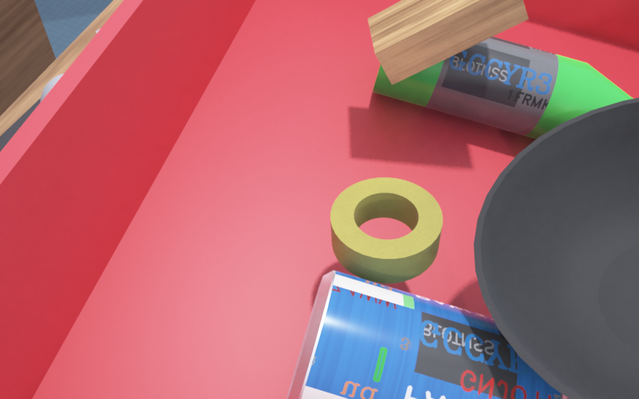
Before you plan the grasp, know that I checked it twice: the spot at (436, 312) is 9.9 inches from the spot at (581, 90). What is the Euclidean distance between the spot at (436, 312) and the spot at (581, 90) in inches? 9.9 inches
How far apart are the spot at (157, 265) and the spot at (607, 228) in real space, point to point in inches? 11.4 inches
